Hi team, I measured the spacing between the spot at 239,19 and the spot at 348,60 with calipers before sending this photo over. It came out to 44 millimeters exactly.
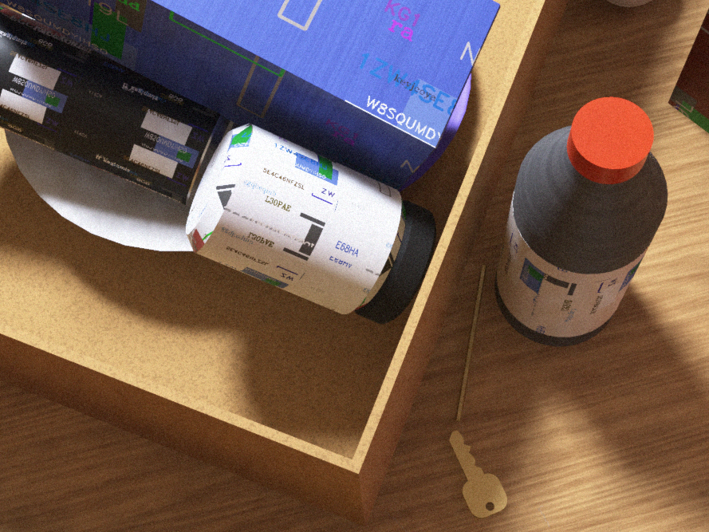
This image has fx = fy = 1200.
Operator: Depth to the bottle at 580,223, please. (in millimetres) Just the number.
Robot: 438
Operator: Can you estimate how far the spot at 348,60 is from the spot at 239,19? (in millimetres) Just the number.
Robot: 44
